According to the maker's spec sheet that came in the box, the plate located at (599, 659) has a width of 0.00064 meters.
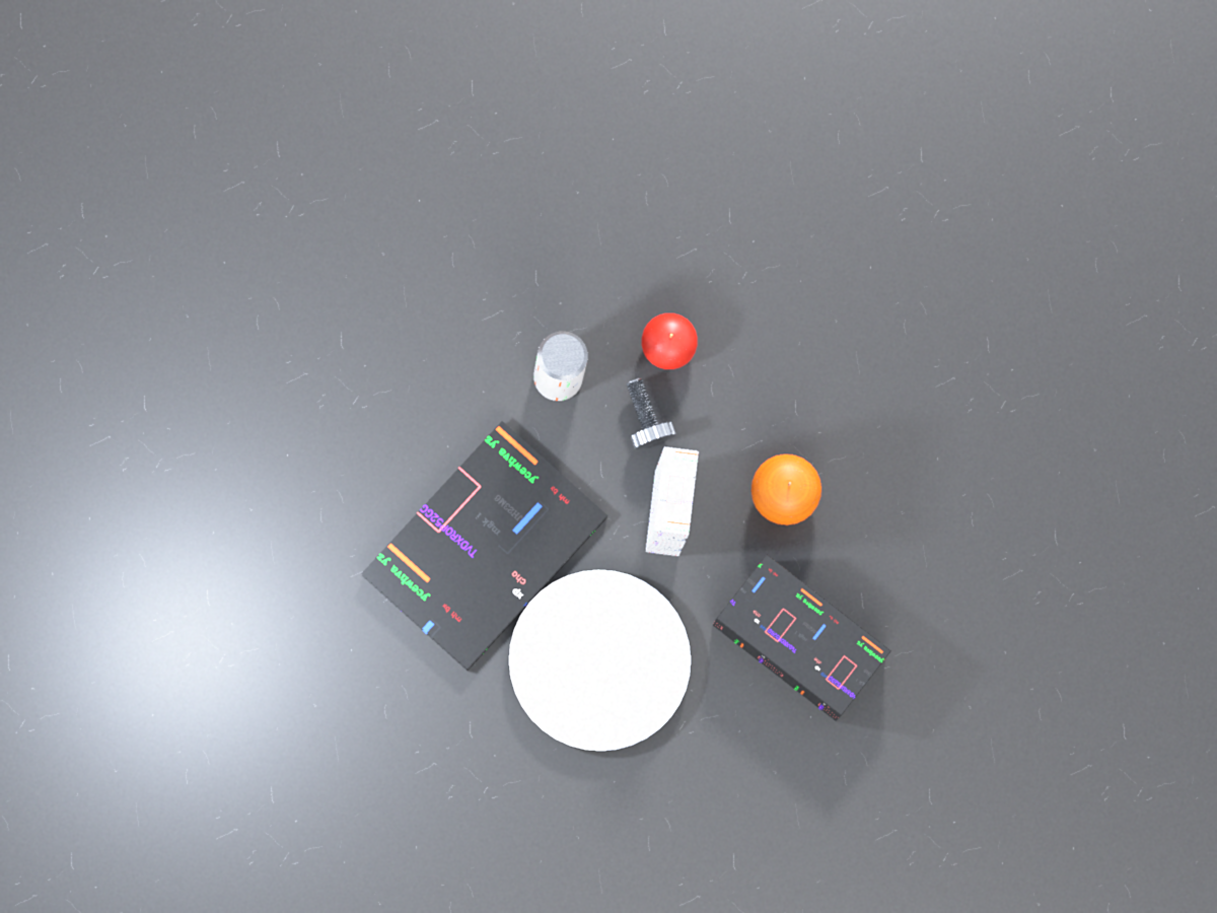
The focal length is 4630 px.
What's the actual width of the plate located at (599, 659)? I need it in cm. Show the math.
0.00064 meters can't be right, so I'll go by the picture.
Depth ≈ 496.8 cm
Edges: (536, 596), (663, 723)
Size in the image = √((663 - 536)² + (723 - 596)²) = 180 px
Real size = depth · size in the image / focal length = 496.8 · 180 / 4630 = 19.3 cm
